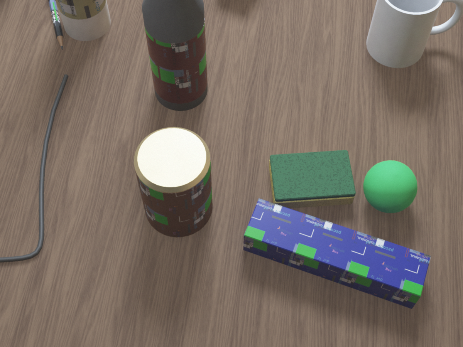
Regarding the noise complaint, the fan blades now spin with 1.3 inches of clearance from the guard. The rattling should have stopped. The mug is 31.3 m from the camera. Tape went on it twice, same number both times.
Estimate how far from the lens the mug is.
I think there's been a mix-up: it looks like 31.3 inches, not 31.3 m.
